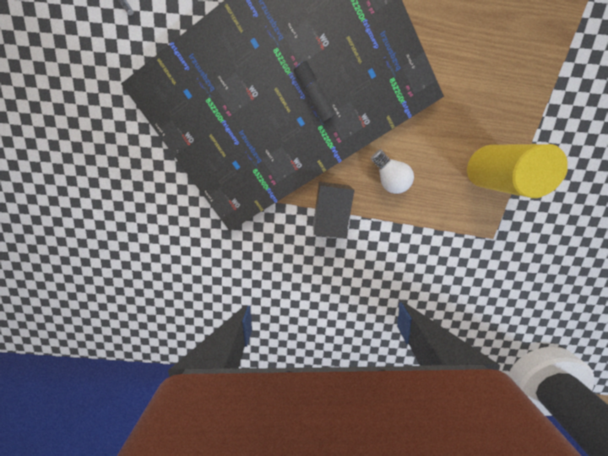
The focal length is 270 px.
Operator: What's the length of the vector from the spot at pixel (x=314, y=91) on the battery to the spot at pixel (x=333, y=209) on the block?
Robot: It's about 4.1 inches.
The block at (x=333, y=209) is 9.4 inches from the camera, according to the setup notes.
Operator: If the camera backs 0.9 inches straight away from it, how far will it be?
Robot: That comes to 10.3 inches.
